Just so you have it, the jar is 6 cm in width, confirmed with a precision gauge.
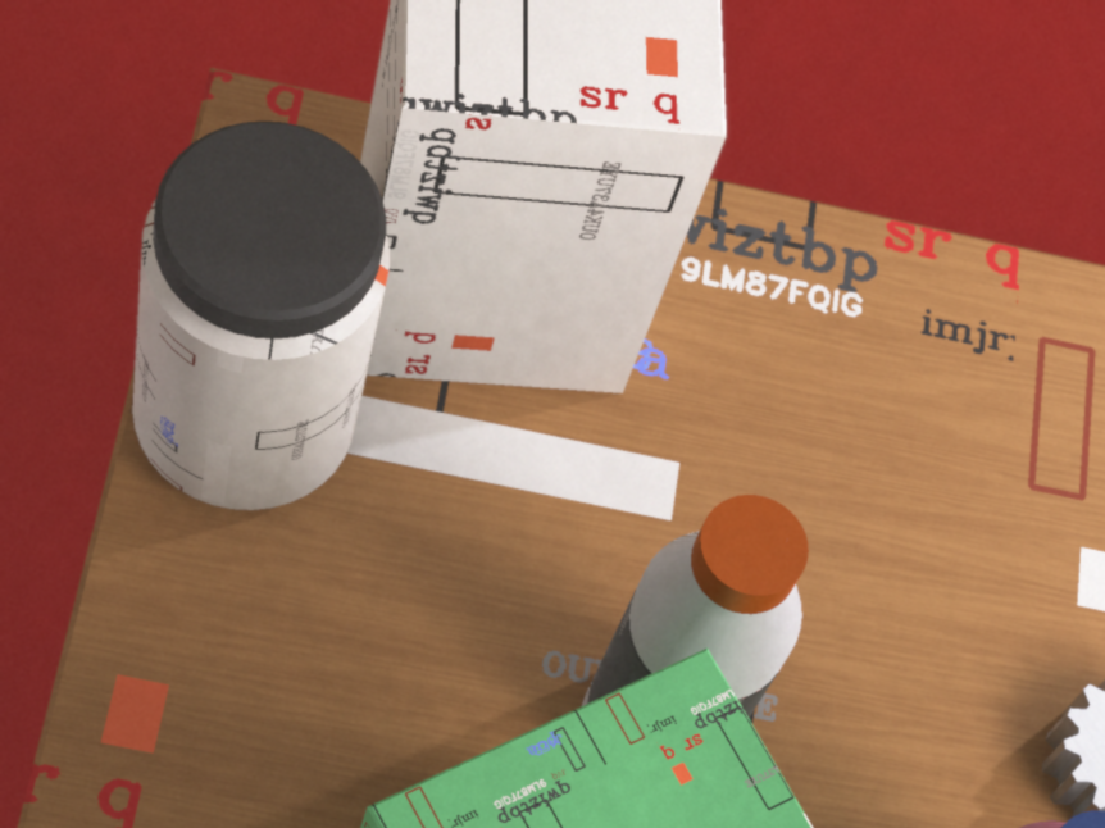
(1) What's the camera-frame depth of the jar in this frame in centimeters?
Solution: 65 cm
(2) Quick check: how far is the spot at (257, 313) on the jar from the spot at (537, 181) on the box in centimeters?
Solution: 8 cm
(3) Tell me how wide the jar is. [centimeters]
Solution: 6 cm
